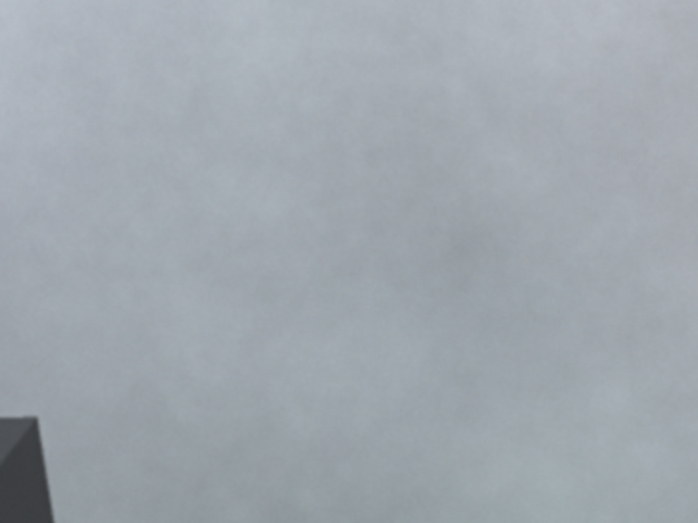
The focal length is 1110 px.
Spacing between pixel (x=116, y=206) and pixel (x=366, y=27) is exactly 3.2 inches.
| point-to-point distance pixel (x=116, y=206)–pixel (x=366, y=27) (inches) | 3.2 |
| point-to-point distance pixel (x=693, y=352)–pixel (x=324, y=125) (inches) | 4.7 |
